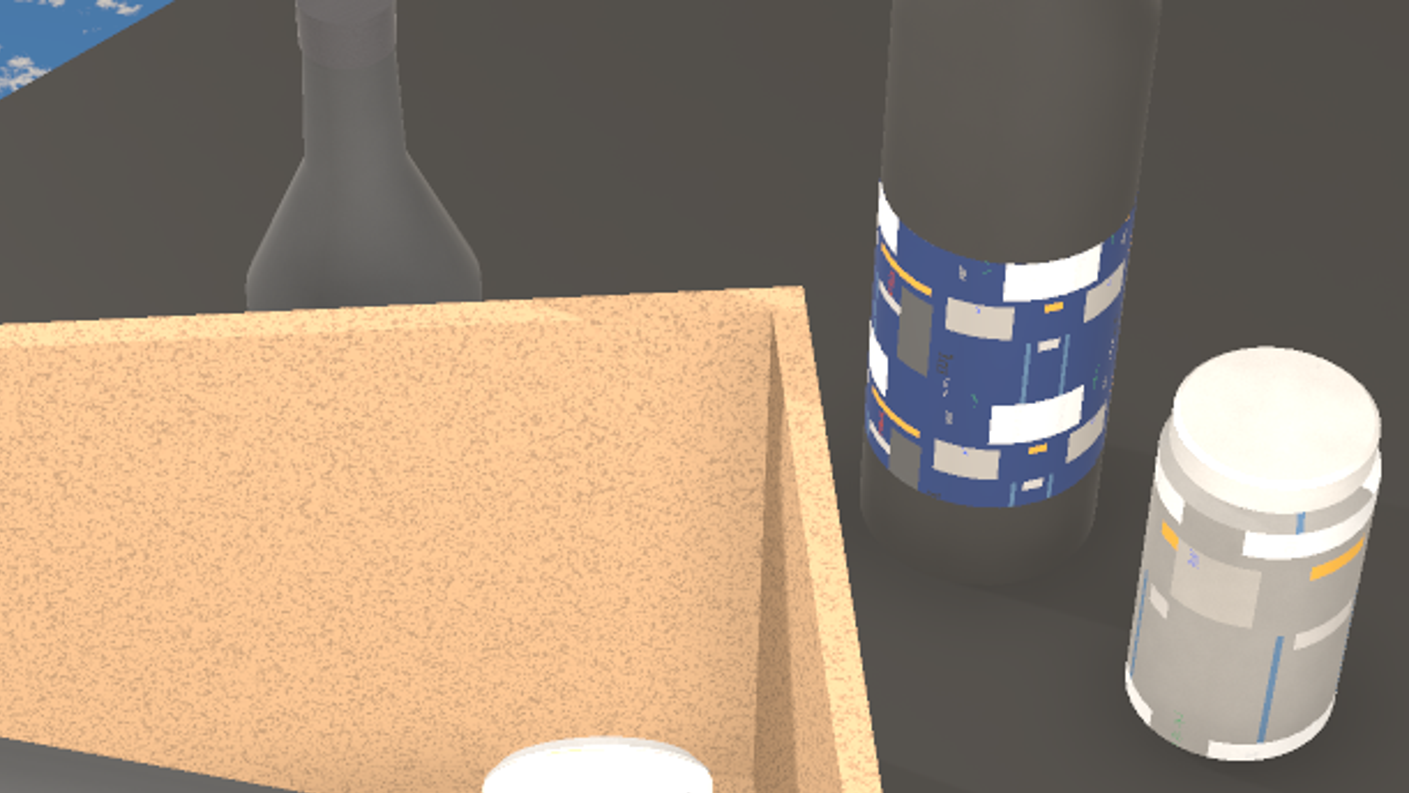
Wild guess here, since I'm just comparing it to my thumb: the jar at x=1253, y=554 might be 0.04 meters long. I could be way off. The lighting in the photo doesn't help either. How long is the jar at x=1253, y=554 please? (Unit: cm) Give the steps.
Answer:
Distance ~ 129.6 cm
Opposite edges: (1210, 757), (1291, 350)
Apparent span = sqrt((1291 - 1210)**2 + (757 - 350)**2) = 415 px
Focal length ~ 3800 px
Physical span = distance * apparent span / focal length = 129.6 * 415 / 3800 = 14.2 cm
